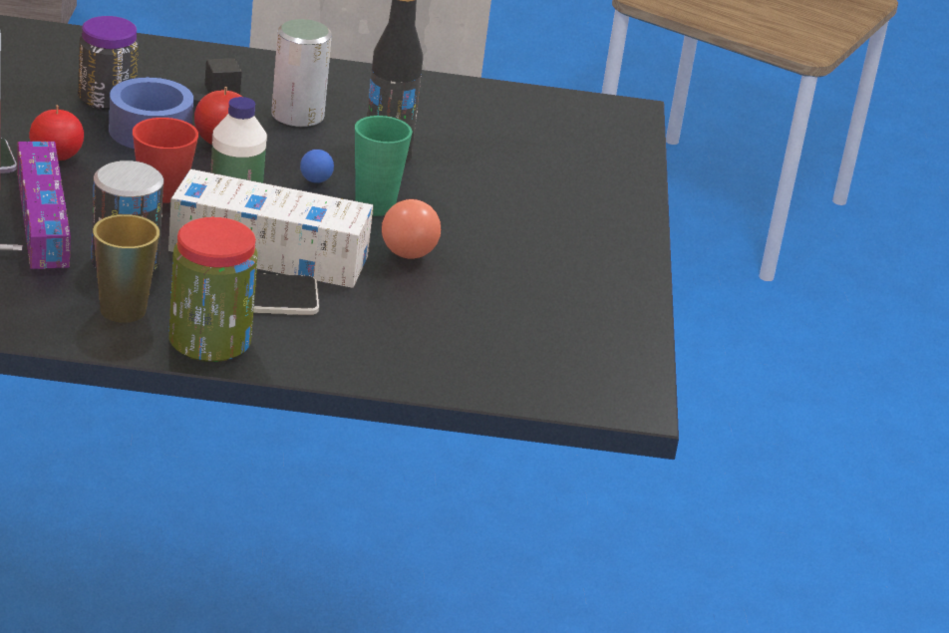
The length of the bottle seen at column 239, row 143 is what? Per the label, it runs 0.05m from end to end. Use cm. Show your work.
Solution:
Real size = 5.0 cm, as given
There's nothing to calculate: the length is 5.0 cm.
